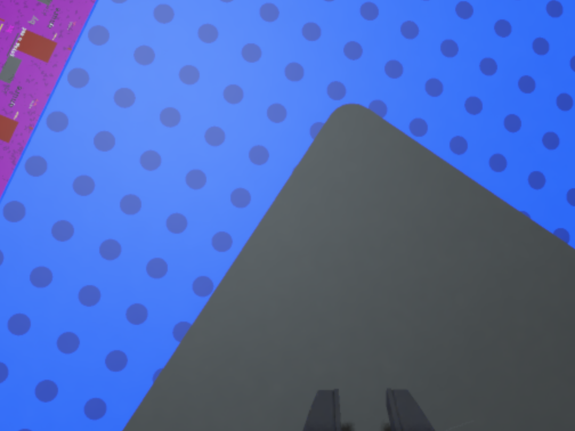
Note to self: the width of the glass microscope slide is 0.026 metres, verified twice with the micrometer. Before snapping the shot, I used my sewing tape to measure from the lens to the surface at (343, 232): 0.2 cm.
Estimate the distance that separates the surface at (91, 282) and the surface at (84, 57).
0.091 metres.
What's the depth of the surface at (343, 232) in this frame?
It looks closer to 0.196 metres, so I'd double-check that 0.2 cm.
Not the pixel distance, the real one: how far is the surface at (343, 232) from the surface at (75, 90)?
0.123 metres.
